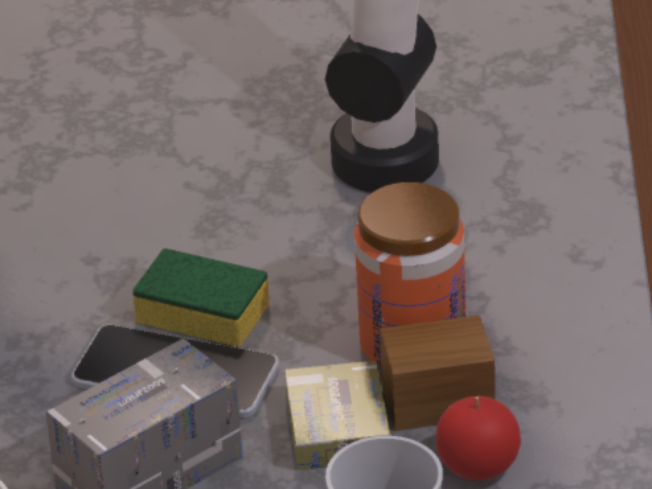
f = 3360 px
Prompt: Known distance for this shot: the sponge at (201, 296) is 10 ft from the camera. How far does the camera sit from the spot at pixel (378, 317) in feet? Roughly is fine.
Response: The camera is 10 ft from the spot at pixel (378, 317).

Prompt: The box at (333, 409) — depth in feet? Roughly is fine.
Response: The depth is 10 ft.

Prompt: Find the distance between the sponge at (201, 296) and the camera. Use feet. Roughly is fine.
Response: No need to estimate: it's 10 ft.

